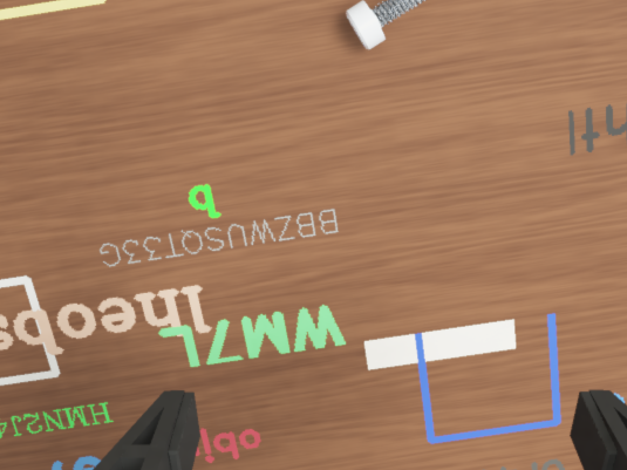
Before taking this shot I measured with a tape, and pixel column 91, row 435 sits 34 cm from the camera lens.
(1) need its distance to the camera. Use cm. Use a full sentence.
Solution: Relative to the camera, pixel column 91, row 435 sits at a depth of 34 cm.
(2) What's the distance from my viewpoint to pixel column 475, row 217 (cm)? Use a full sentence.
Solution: Pixel column 475, row 217 is at a depth of 30 cm.
